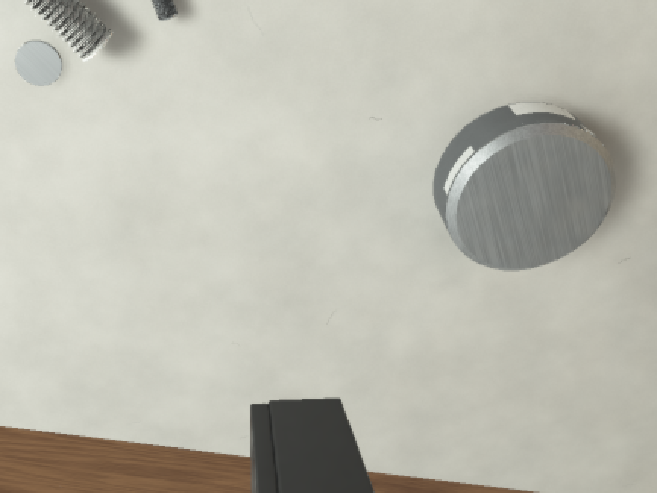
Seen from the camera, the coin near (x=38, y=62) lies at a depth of 36 cm.
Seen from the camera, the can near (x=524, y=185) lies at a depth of 40 cm.
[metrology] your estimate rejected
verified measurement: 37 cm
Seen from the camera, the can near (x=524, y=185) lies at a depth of 37 cm.
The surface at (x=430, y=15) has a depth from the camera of 35 cm.
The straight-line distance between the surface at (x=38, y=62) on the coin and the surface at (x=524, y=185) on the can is 23 cm.
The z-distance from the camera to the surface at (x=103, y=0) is 33 cm.
